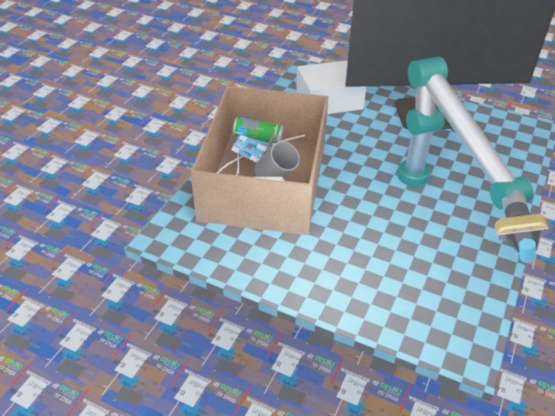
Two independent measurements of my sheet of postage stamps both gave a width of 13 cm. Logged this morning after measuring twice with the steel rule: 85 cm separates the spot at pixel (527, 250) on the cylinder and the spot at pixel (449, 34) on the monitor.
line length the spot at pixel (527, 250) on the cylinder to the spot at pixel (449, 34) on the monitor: 85 cm
